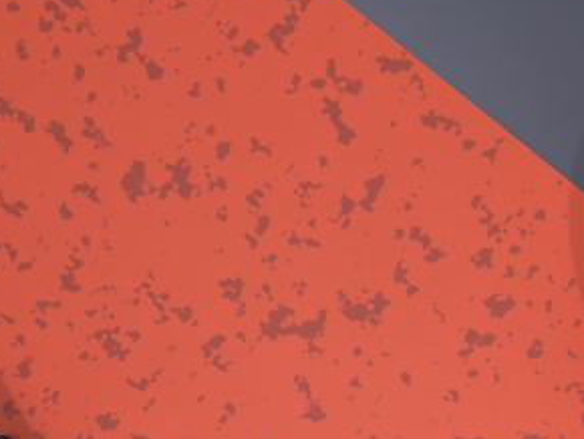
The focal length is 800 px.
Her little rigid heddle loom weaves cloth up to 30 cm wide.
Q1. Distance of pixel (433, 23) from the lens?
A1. approx. 19.6 cm

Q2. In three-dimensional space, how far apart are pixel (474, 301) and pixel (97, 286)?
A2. approx. 9.7 cm

